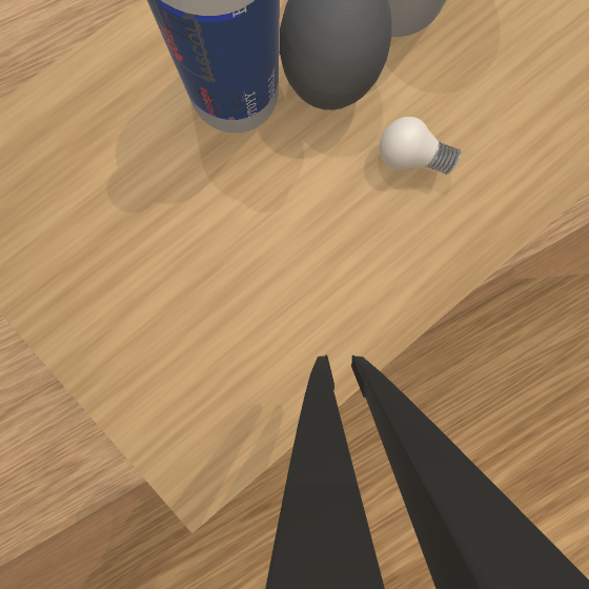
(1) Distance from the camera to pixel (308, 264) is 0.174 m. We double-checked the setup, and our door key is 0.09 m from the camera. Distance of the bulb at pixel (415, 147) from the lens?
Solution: That's 0.154 m.
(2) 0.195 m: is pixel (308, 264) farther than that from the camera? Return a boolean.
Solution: false
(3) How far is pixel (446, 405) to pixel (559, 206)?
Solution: Straight line: 0.456 m.
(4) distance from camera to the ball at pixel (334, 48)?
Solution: 0.127 m.
